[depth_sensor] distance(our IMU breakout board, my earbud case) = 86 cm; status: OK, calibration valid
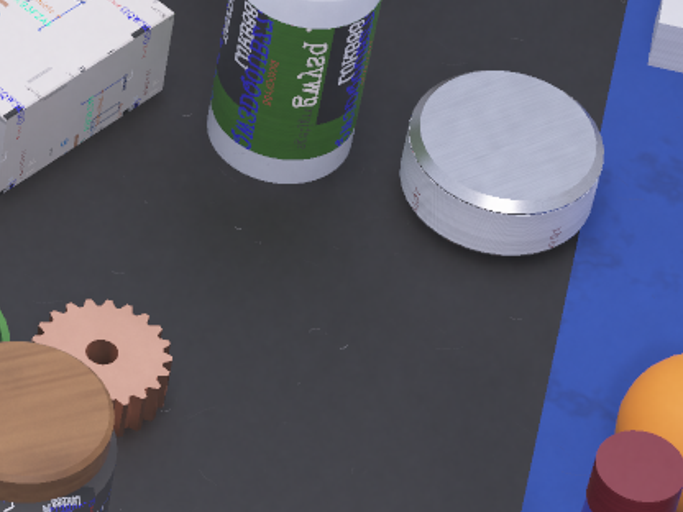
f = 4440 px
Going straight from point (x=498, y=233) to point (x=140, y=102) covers 17 cm.
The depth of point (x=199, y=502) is 179 cm.
